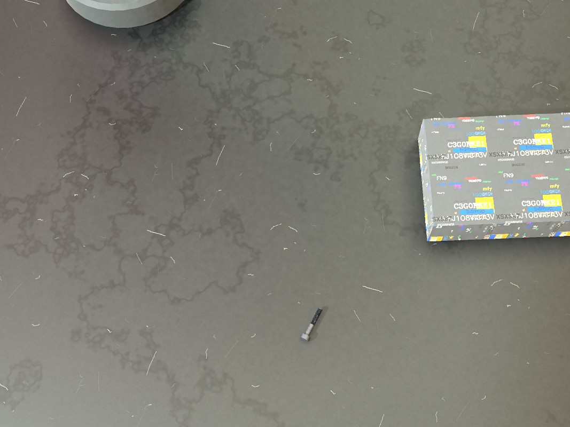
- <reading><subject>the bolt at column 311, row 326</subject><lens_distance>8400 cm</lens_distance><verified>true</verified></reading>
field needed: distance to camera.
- It looks closer to 64.7 cm, so I'd double-check that 8400 cm.
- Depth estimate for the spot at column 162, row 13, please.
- About 74.2 cm.
